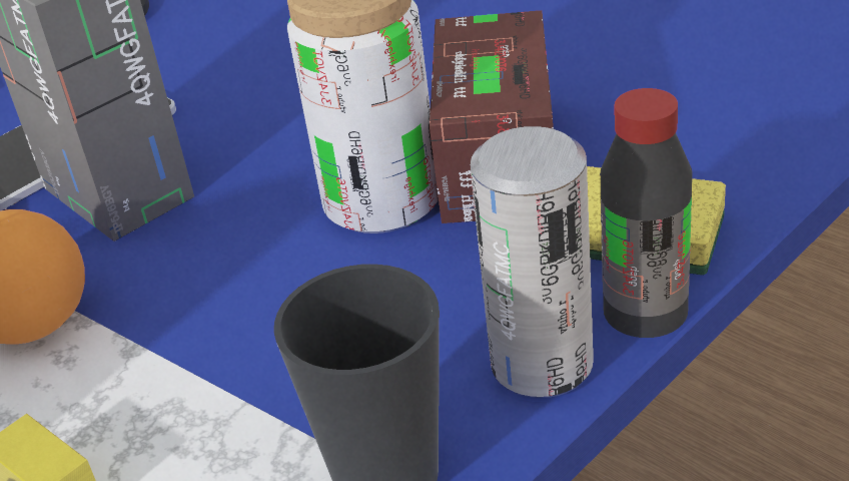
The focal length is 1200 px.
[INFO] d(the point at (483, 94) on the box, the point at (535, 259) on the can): 189 mm
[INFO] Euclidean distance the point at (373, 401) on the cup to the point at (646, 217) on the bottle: 174 mm
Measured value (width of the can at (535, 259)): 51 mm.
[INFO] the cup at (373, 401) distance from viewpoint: 505 mm
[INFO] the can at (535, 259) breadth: 51 mm
